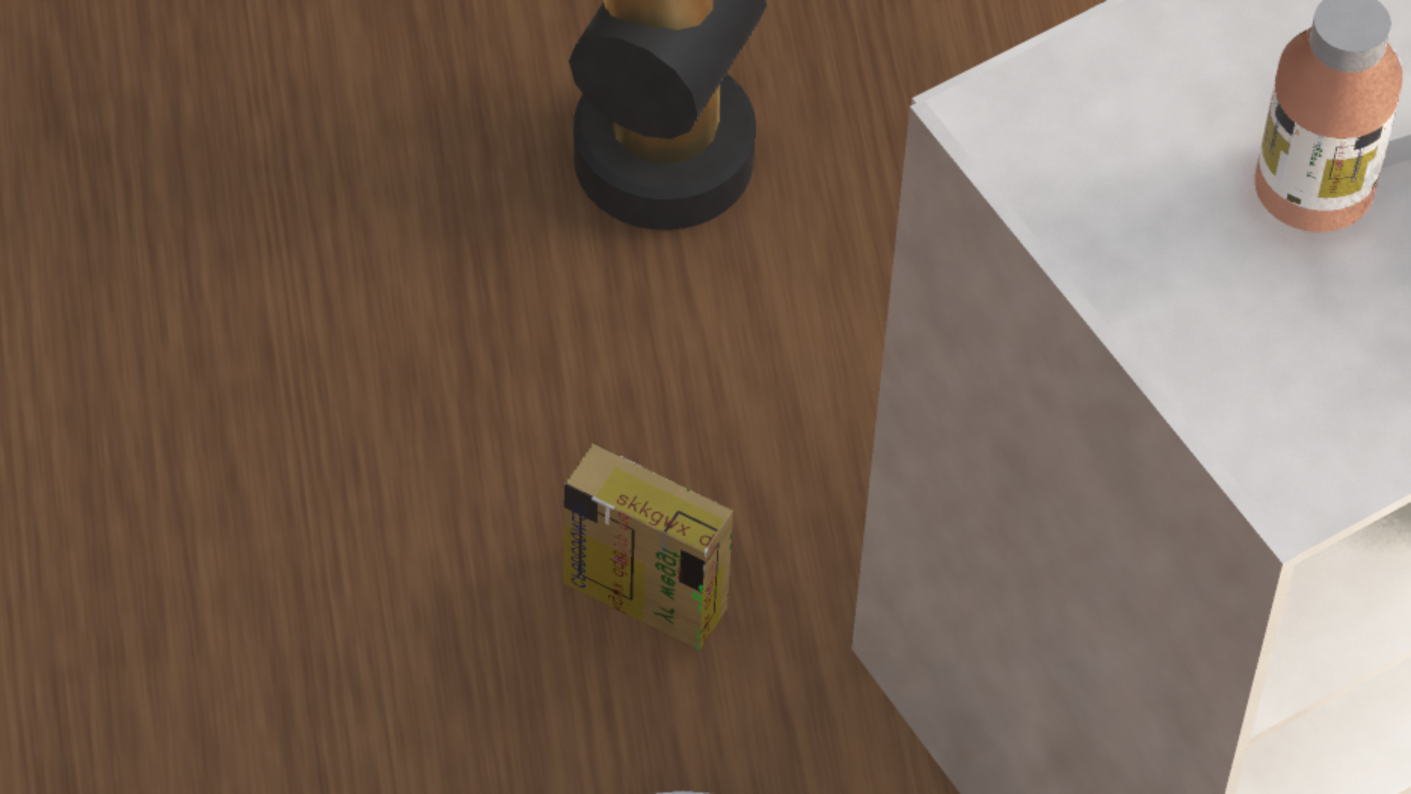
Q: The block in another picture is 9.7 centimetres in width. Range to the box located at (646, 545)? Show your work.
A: Physical span ~ 9.0 cm
Edge pixels: (564, 505), (728, 586)
Span in the image = sqrt((728 - 564)**2 + (586 - 505)**2) = 183 px
Focal length ~ 4740 px
Depth = focal length * physical span / span in the image = 4740 * 9.0 / 183 = 233.1 cm
